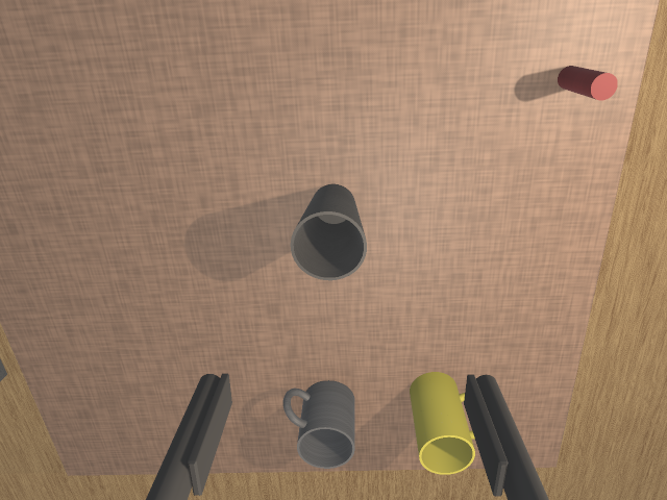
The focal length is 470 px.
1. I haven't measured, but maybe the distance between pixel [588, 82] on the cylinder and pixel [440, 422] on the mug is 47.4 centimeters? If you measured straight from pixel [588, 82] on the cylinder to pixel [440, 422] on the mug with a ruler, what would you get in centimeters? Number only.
40.2
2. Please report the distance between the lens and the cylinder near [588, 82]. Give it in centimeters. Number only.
41
